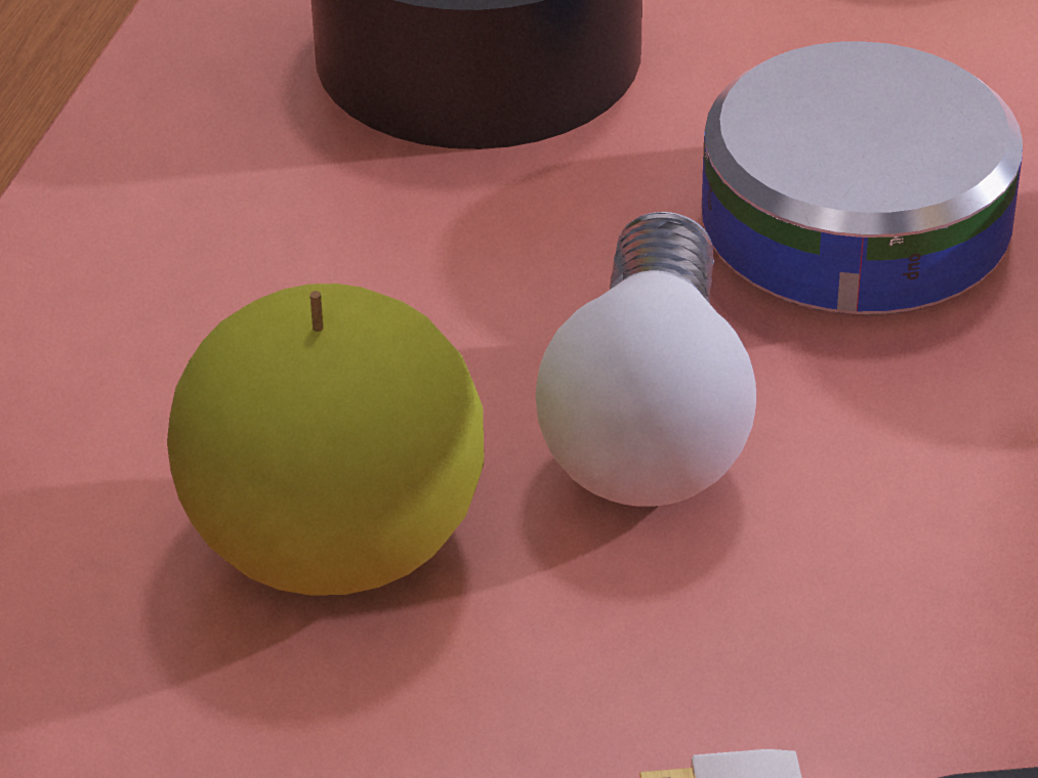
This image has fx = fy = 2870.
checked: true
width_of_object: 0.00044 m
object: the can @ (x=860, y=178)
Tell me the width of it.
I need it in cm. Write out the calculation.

0.00044 m can't be right, so I'll go by the picture.
Distance: about 76.1 cm
Edges: (703, 164), (1016, 192)
Size in the image = sqrt((1016 - 703)^2 + (192 - 164)^2) = 314 px
True size = distance * size in the image / focal length = 76.1 * 314 / 2870 = 8.3 cm
